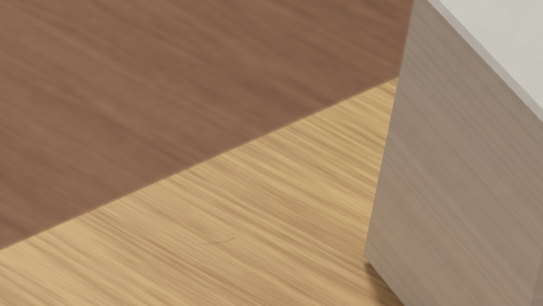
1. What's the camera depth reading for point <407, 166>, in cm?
55.8 cm
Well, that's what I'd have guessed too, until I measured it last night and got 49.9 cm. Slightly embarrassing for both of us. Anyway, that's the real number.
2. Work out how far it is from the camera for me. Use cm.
49.9 cm
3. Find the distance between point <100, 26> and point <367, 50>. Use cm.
16.6 cm
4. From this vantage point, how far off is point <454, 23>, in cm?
48.4 cm
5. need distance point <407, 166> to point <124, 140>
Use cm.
149.1 cm
